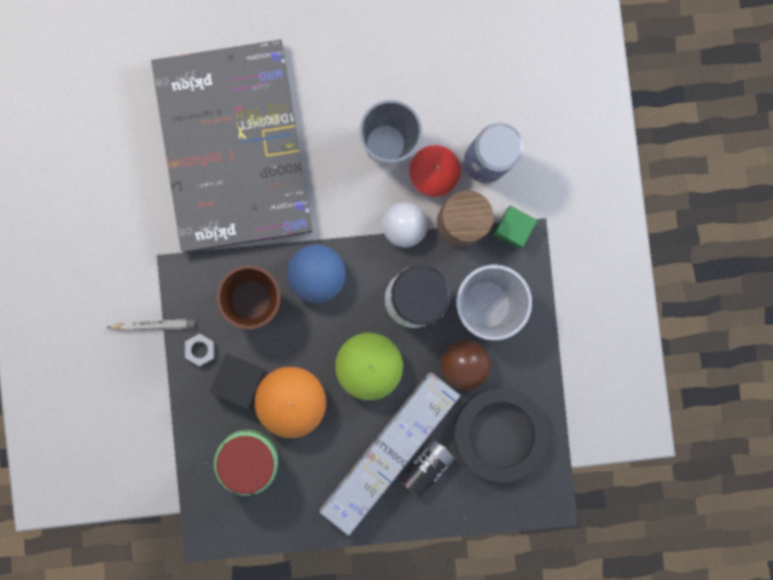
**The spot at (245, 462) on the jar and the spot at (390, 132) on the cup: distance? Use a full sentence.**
The vector from the spot at (245, 462) on the jar to the spot at (390, 132) on the cup has a length of 0.42m.

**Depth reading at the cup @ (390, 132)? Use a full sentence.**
Along the camera's viewing axis, the cup @ (390, 132) is 1.92m out.

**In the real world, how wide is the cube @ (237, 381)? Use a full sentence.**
Measured across, the cube @ (237, 381) comes to 0.05m.

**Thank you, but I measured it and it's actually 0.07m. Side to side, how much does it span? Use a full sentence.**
In reality, the cube @ (237, 381) is 0.07m wide.

